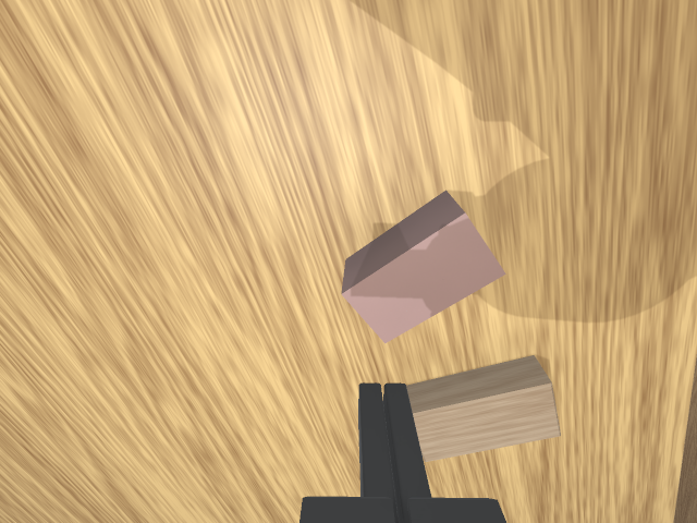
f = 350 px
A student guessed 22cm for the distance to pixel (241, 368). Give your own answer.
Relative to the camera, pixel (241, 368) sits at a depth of 25.7cm.
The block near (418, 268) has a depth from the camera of 16.9cm.
